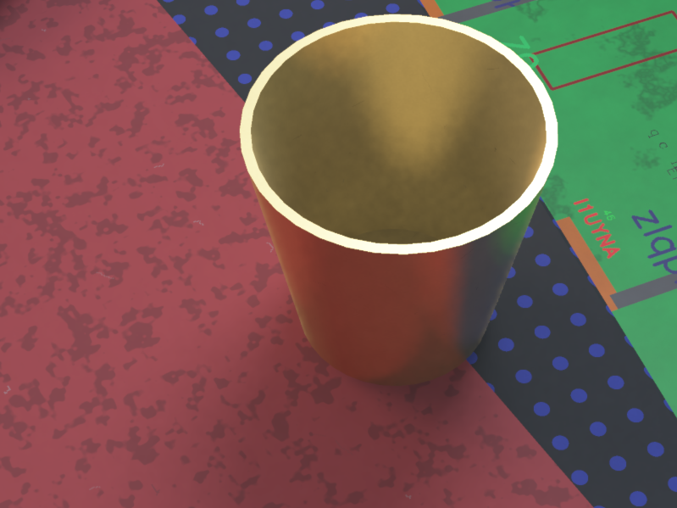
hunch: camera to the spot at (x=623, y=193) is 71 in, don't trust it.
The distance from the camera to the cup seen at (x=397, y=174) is 19 in.
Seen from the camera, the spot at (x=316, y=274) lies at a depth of 16.4 in.
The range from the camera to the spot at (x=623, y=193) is 56.4 in.
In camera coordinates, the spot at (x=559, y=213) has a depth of 55.9 in.
